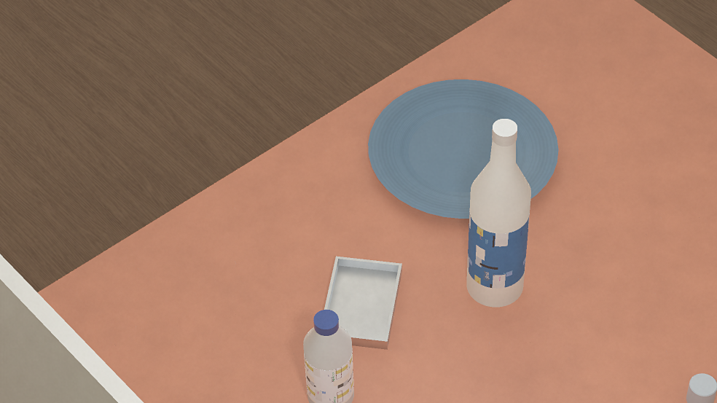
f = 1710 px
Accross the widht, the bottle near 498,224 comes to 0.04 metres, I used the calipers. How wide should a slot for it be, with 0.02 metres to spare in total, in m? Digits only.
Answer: 0.06
